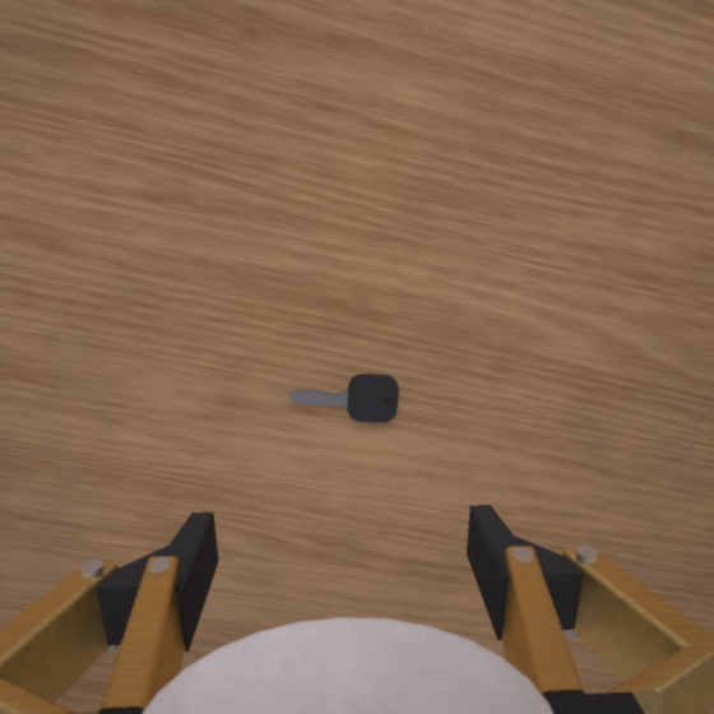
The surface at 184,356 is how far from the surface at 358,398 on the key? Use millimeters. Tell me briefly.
Approximately 93 millimeters.
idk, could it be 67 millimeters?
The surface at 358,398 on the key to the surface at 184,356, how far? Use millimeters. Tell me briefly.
It's about 93 millimeters.
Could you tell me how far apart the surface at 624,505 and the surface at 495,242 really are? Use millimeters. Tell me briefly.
Roughly 178 millimeters in a straight line.
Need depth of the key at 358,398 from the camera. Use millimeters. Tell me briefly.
It's about 257 millimeters away.
